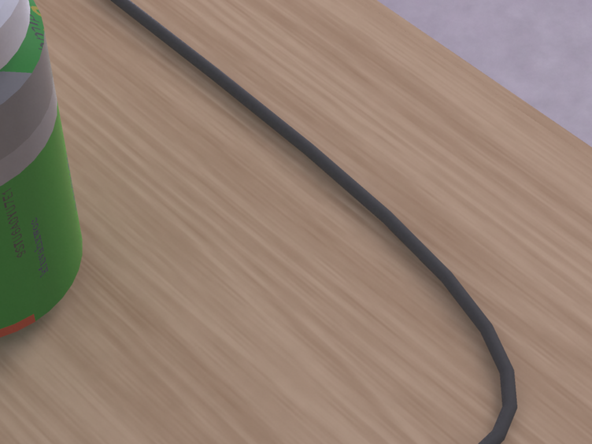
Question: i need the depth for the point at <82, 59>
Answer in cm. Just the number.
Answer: 50

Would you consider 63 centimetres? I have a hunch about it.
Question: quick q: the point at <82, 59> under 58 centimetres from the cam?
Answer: yes

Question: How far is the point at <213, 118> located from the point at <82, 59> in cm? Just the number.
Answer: 5

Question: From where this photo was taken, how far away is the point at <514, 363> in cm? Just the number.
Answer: 42

